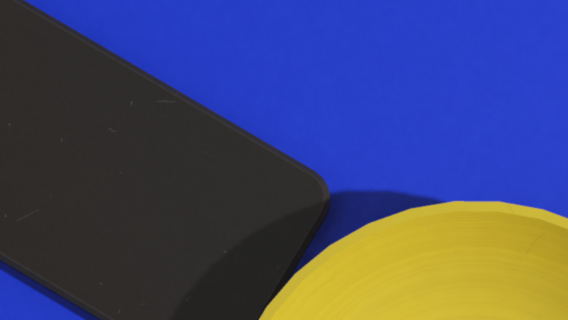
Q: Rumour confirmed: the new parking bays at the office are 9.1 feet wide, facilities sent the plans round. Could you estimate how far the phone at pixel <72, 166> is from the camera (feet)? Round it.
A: 4 feet
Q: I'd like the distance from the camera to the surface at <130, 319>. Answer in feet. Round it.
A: 4 feet
